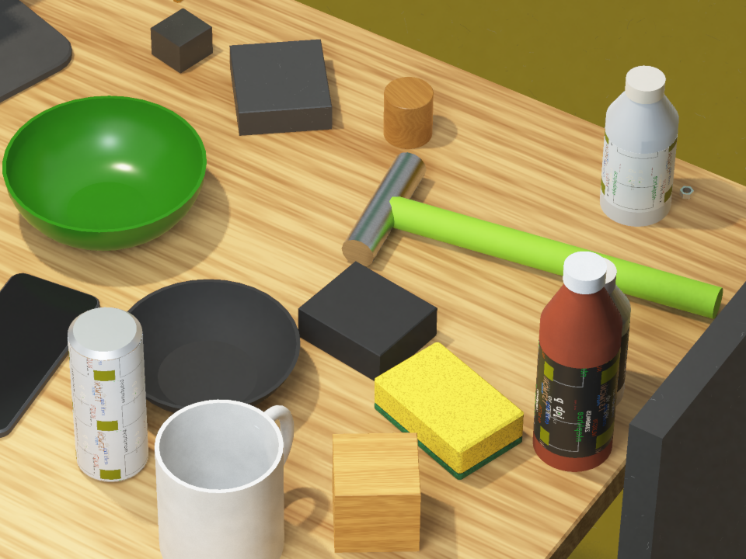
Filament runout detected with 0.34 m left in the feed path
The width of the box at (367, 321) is 0.09 m.
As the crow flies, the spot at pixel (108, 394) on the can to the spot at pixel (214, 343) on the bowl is 0.18 m.
